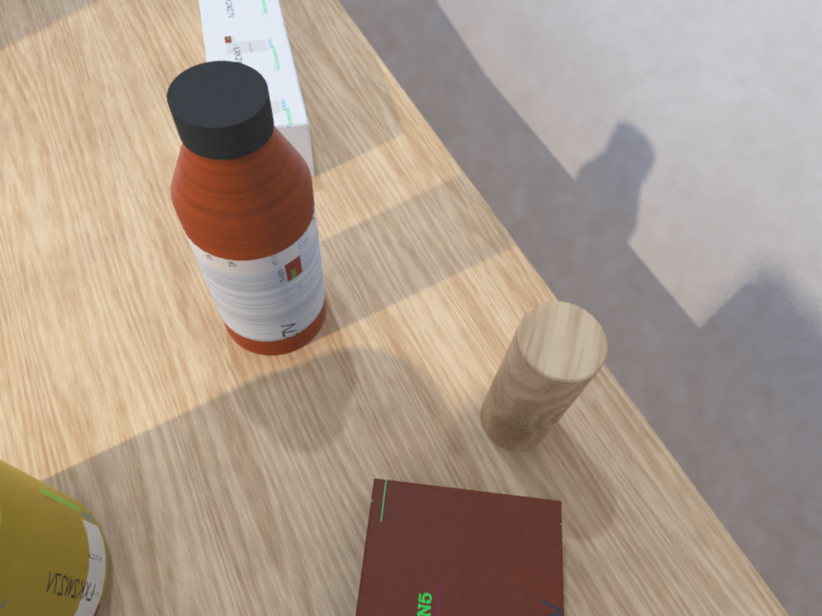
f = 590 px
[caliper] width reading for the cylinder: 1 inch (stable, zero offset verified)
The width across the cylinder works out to 1 inch.
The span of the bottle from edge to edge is 1.6 inches.
